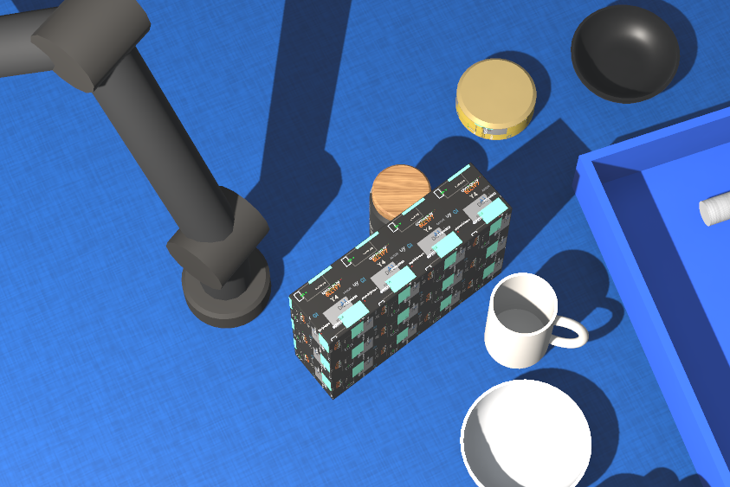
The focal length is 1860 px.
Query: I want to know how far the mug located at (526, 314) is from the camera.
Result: about 1.91 metres
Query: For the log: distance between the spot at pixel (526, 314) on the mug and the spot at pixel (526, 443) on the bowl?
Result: about 0.14 metres
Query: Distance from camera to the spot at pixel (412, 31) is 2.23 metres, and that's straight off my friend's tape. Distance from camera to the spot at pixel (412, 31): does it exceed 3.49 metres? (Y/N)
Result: N
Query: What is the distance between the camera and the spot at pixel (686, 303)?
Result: about 2.09 metres
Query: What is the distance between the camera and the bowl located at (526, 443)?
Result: about 2.03 metres
